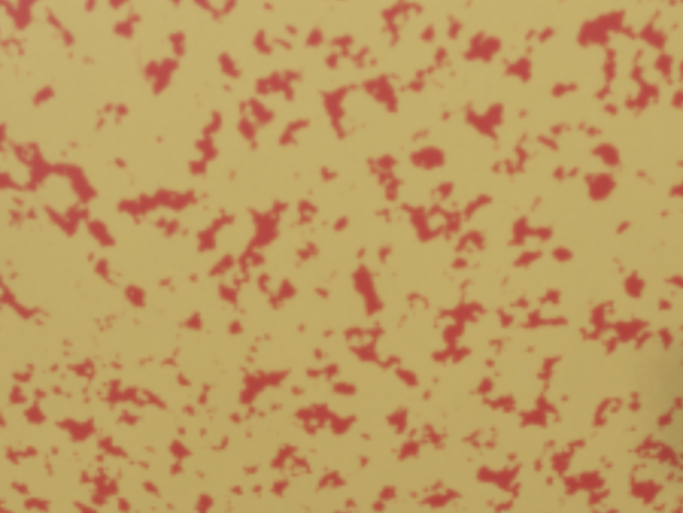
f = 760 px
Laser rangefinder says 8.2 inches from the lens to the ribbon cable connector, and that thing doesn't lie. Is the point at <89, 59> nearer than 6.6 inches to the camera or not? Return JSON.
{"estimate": true}
